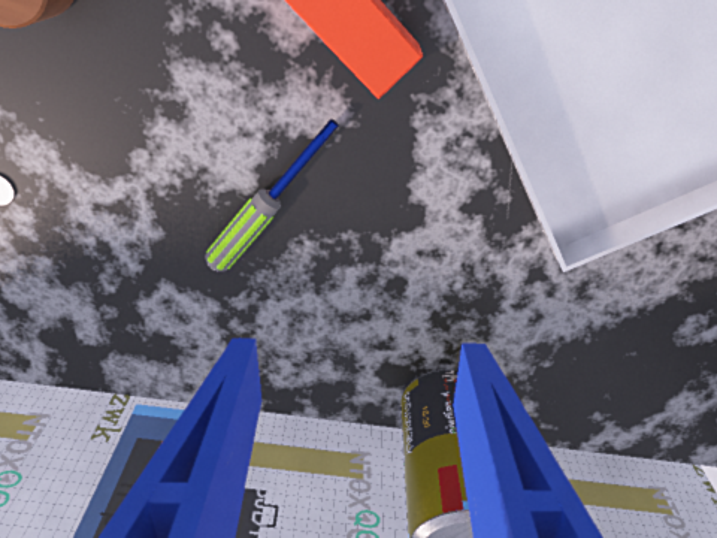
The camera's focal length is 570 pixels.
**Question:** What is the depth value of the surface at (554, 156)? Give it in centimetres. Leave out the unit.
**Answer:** 32.4

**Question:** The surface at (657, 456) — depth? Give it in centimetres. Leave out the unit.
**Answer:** 46

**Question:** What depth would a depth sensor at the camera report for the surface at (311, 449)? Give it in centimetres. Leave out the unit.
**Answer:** 68.7

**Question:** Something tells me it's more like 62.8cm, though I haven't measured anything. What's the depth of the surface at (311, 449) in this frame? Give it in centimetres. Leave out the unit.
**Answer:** 68.7

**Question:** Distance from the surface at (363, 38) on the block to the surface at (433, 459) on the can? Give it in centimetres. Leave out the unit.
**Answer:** 24.2

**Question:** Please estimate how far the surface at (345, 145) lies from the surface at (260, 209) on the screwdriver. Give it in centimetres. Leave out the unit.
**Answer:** 6.1

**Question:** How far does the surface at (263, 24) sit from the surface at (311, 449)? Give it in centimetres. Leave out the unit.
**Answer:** 52.1

